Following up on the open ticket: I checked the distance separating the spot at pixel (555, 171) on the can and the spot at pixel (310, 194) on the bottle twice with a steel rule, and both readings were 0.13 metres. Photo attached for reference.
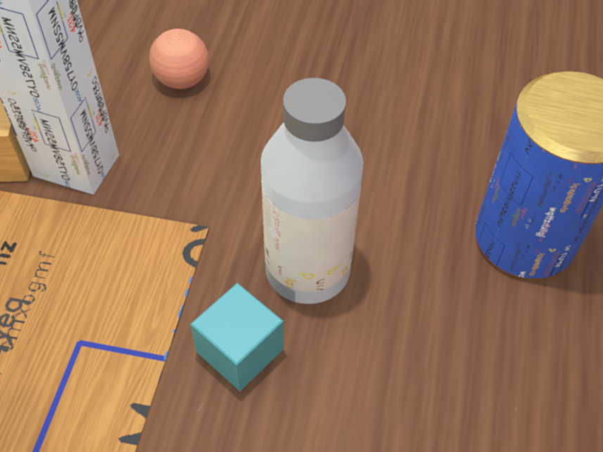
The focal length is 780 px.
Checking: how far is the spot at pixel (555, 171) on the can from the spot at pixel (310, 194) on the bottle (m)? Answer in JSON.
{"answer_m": 0.13}
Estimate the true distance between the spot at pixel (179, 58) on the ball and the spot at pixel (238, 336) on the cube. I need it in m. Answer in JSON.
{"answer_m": 0.224}
